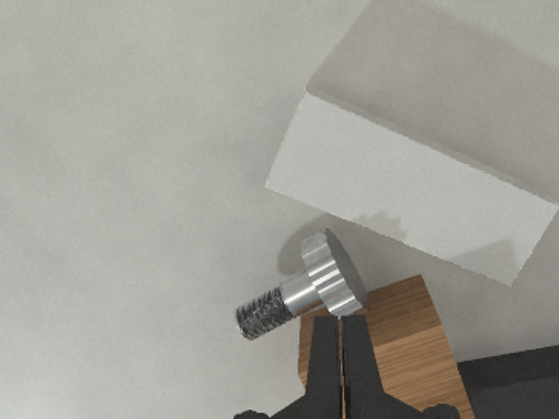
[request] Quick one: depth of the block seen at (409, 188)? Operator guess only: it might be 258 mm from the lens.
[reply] ~243 mm
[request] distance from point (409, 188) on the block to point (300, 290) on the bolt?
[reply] ~75 mm
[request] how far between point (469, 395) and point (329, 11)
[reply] ~219 mm
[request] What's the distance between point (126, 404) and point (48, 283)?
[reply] ~90 mm
